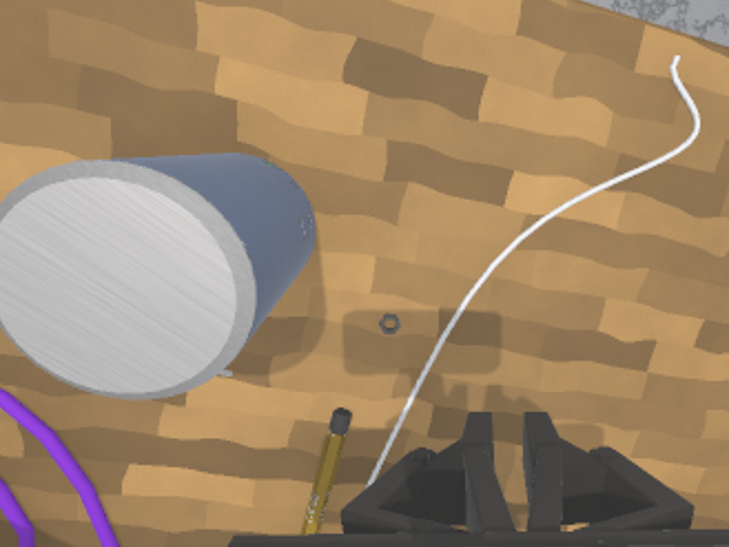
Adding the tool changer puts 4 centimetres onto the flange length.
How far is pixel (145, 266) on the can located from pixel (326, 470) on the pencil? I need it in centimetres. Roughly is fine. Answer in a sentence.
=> Taking depth into account, pixel (145, 266) on the can and pixel (326, 470) on the pencil are 18 centimetres apart.
